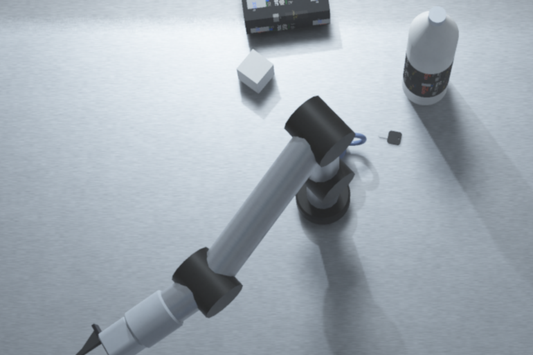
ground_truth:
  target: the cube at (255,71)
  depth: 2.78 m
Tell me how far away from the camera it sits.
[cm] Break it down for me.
Distance = 278.0 cm (your figure)
Answer: 278.0 cm
